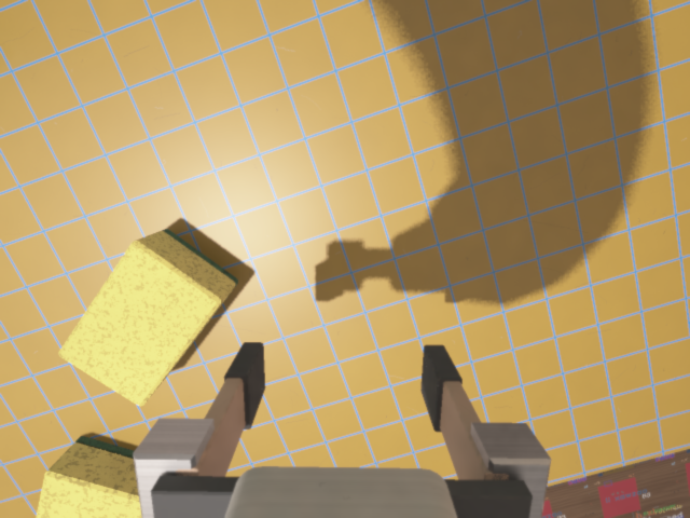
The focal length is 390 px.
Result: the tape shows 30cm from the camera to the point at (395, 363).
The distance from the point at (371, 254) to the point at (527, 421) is 19cm.
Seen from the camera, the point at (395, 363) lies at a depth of 30cm.
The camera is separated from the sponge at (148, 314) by 24cm.
